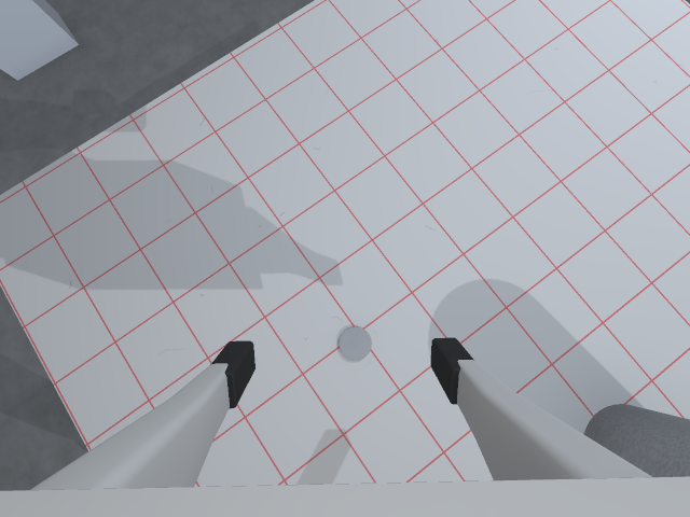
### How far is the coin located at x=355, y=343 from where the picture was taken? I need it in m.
Roughly 0.17 m.

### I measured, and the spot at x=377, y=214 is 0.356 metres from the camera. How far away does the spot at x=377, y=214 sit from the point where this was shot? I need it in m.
0.356 m.

